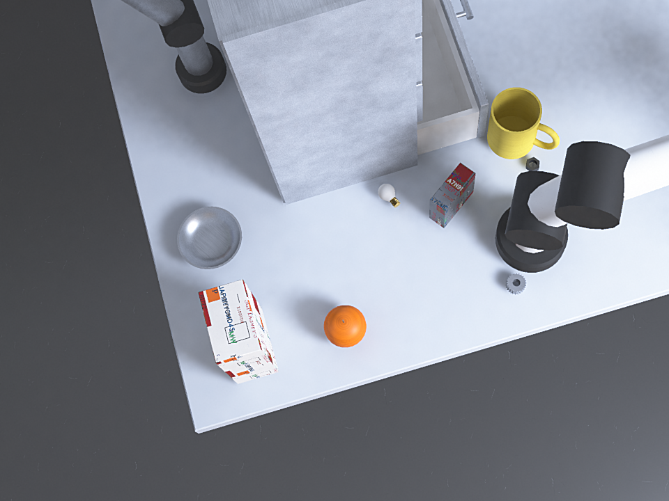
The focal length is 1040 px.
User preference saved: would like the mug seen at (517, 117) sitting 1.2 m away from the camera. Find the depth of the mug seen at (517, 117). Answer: Roughly 1.59 m
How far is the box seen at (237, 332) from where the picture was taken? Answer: Roughly 1.36 m
